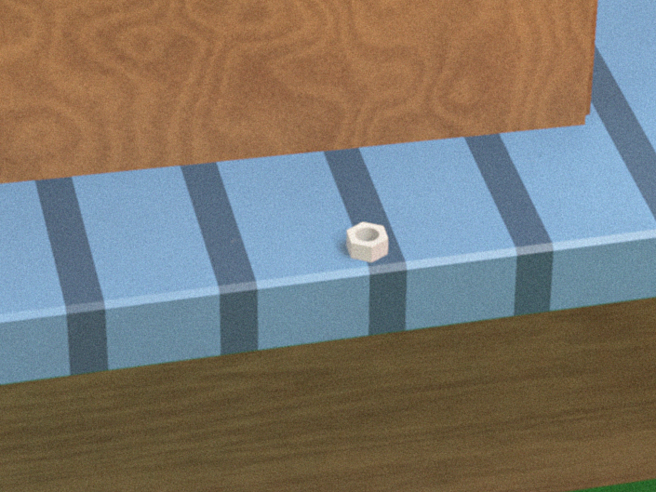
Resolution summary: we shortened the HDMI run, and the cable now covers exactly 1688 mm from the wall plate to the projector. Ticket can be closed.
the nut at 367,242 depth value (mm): 962
